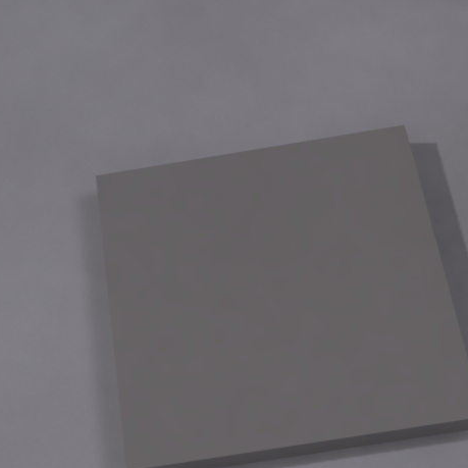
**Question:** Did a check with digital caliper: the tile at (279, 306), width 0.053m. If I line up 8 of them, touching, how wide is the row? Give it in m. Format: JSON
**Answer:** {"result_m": 0.424}

